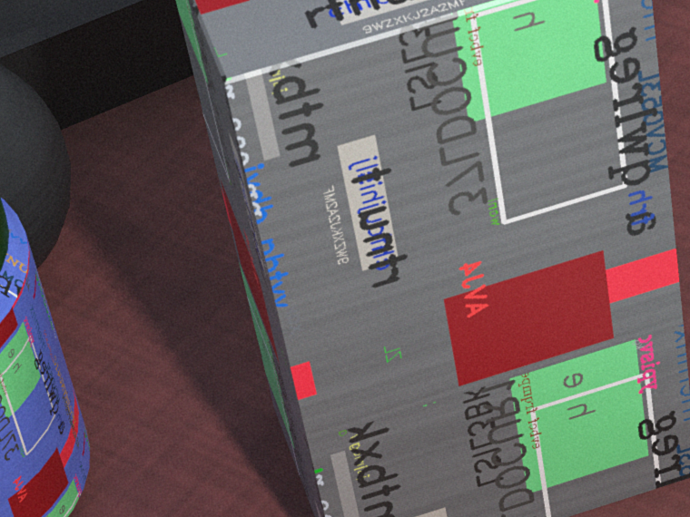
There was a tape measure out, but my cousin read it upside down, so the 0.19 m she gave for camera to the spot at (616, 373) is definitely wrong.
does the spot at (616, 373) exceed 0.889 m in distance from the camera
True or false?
false
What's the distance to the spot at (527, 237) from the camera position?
I'd estimate 0.663 m.
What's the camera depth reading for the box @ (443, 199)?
0.649 m or so.
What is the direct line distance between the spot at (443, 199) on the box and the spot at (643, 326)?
It's about 0.073 m.
